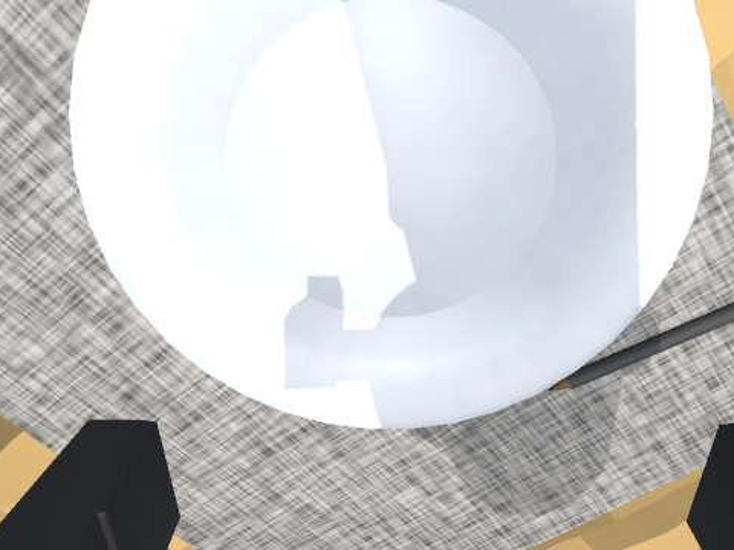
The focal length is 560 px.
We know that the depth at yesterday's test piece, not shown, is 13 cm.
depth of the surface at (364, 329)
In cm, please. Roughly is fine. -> 23 cm
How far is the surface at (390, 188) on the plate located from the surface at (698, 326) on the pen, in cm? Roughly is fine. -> 14 cm
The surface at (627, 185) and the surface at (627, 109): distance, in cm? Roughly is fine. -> 3 cm
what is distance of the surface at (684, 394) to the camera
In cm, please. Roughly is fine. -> 25 cm
